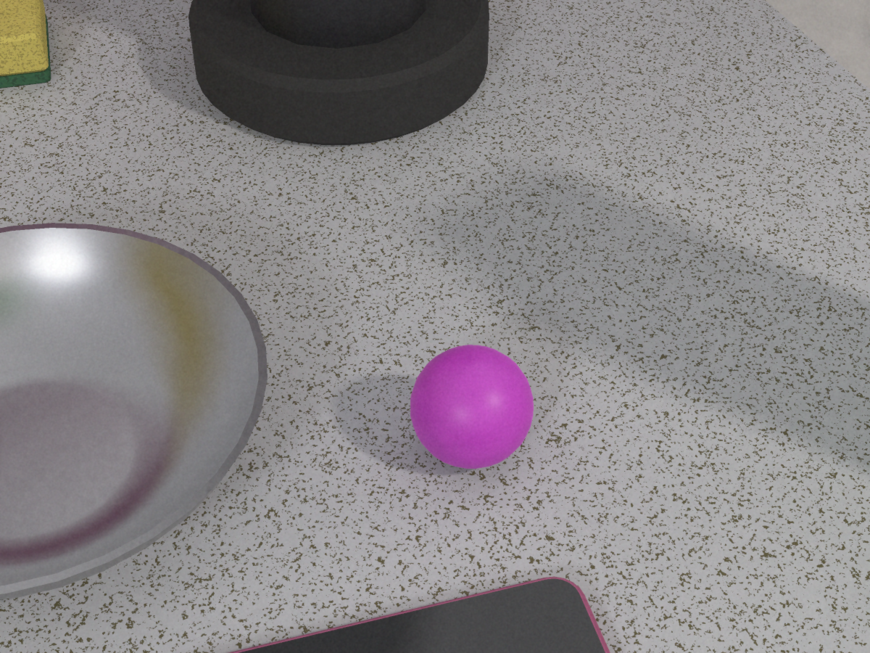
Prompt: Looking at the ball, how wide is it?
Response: 4.2 centimeters

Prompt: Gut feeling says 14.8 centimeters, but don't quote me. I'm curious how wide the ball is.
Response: 4.2 centimeters

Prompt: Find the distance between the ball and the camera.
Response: 45.2 centimeters

